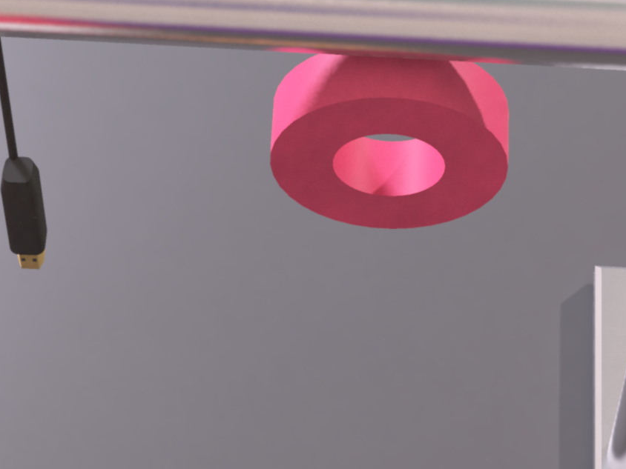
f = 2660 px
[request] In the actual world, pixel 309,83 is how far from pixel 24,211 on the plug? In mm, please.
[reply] Roughly 113 millimeters in a straight line.
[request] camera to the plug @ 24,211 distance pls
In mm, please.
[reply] That's 806 millimeters.
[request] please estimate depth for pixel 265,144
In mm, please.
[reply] The camera is 1025 millimeters from pixel 265,144.
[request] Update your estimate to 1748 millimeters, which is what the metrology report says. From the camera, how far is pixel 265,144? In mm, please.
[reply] Depth: 1748 millimeters.
